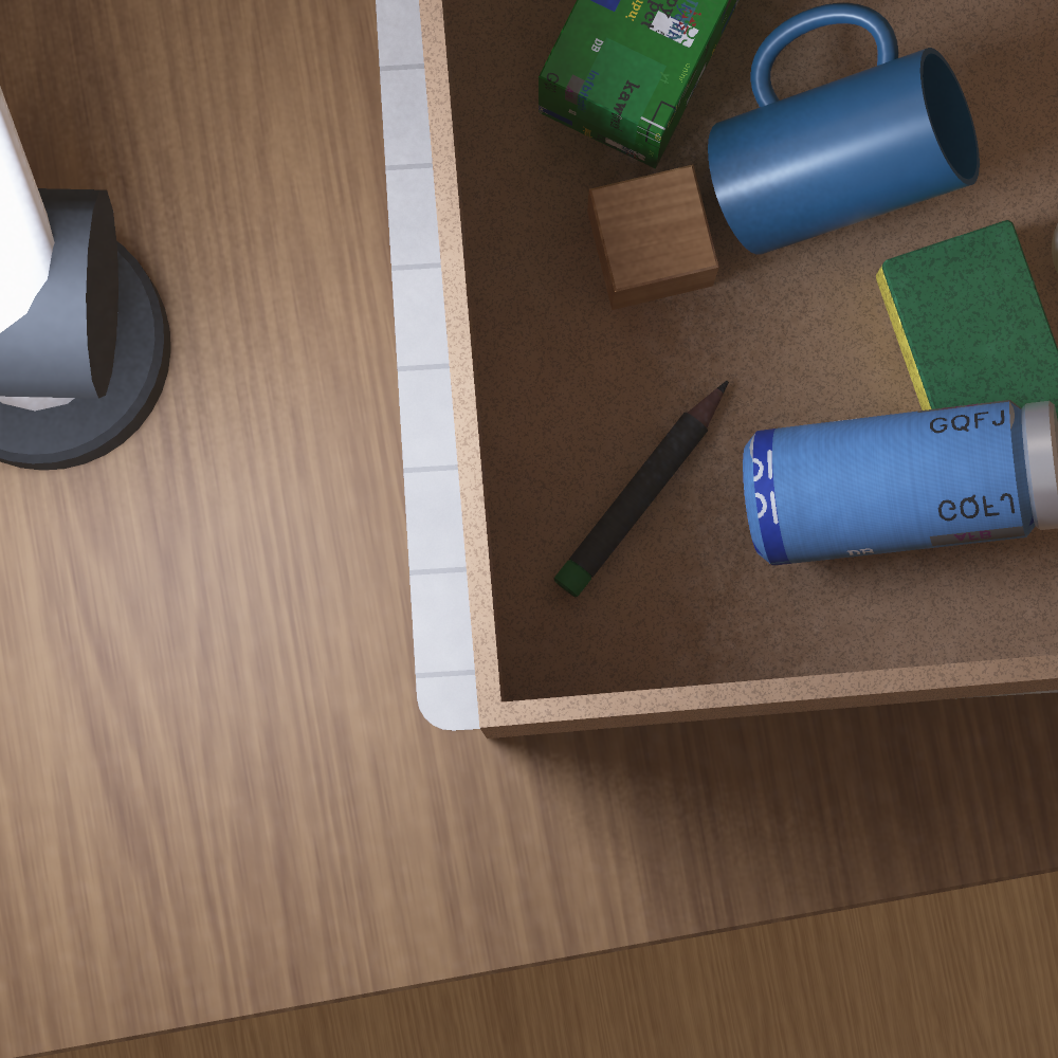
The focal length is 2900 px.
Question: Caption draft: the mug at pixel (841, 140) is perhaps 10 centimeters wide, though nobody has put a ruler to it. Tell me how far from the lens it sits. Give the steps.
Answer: Physical span ~ 12.5 cm
Edge pixels: (708, 157), (954, 76)
Apparent span = sqrt((954 - 708)**2 + (157 - 76)**2) = 259 px
Depth = focal length * physical span / apparent span = 2900 * 12.5 / 259 = 140.0 cm
